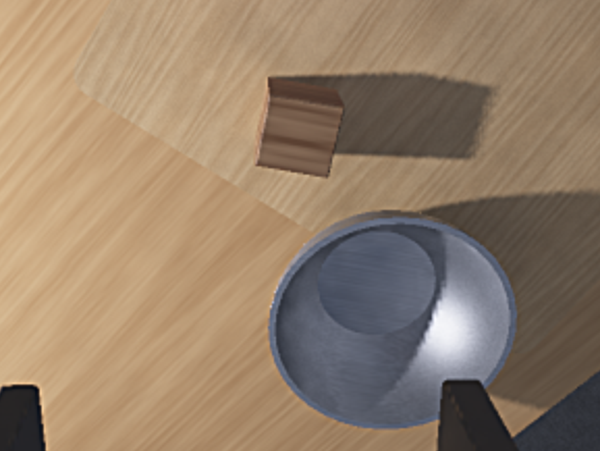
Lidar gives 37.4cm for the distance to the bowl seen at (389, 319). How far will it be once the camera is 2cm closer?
35.4cm.

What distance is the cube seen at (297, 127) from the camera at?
Roughly 29.7cm.

